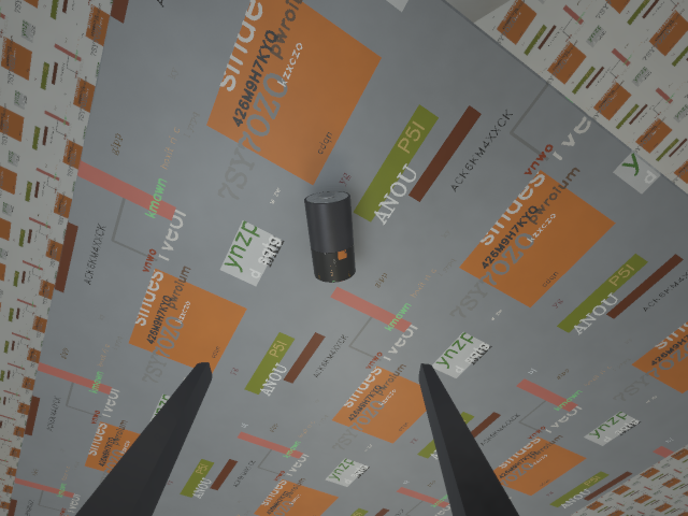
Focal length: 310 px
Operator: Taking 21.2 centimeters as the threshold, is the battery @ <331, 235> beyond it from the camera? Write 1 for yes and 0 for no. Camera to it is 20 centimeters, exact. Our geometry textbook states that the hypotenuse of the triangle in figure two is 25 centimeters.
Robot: 0.
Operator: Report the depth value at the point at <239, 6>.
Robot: 17.3 centimeters.
